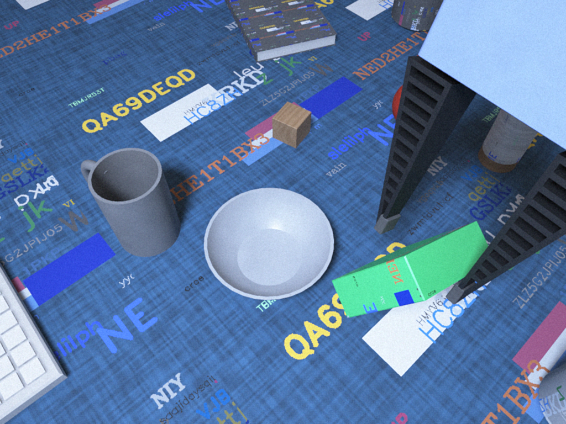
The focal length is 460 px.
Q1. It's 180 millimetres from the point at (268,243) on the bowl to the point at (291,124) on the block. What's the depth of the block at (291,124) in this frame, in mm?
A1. 645 millimetres

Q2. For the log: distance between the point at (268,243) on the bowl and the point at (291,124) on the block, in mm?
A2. 180 millimetres

